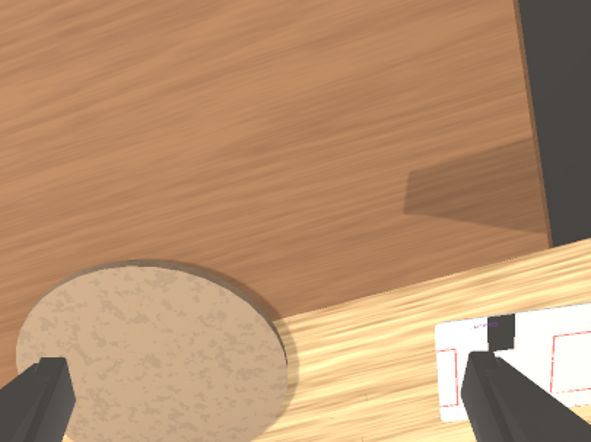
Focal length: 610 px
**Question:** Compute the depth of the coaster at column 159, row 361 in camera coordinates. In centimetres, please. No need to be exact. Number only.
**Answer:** 23

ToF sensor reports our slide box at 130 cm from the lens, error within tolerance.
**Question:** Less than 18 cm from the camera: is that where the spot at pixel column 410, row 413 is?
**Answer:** no

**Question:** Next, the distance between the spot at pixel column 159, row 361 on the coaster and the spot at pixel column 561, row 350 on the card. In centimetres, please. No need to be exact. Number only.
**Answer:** 15

